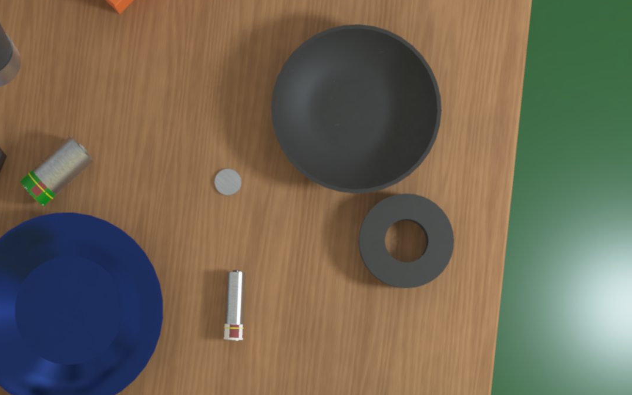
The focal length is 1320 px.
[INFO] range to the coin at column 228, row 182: 99 cm
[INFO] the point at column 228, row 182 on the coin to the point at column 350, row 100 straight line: 11 cm
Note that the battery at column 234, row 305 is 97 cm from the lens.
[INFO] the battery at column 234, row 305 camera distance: 97 cm
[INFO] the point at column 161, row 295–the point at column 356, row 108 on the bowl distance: 20.1 cm
